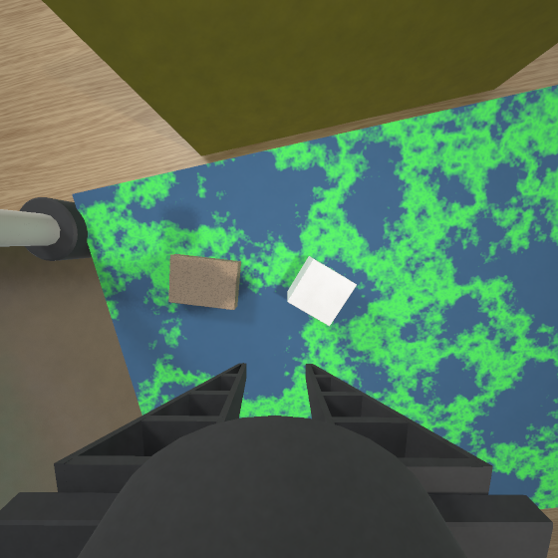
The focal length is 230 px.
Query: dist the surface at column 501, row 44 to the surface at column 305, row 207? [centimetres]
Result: I get 91.6 centimeters.
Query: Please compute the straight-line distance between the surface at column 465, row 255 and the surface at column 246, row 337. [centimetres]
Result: About 34.4 centimeters apart.
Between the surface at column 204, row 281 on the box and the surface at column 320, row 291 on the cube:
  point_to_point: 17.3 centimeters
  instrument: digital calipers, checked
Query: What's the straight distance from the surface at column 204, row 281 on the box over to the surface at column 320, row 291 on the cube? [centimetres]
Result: It comes to 17.3 centimeters.
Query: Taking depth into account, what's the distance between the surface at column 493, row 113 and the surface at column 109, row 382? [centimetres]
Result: 91.7 centimeters
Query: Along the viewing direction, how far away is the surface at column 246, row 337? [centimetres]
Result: It's 38.7 centimeters away.
